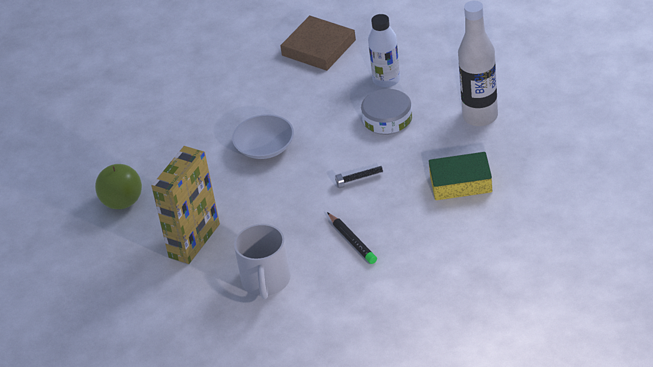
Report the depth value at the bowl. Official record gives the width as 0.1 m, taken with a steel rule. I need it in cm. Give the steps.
Physical size = 10.0 cm (as stated)
Edges: (232, 136), (293, 136)
Size in the image = 293 - 232 = 61 px
Focal length: about 1770 px
Depth = focal length * physical size / size in the image = 1770 * 10.0 / 61 = 290.2 cm
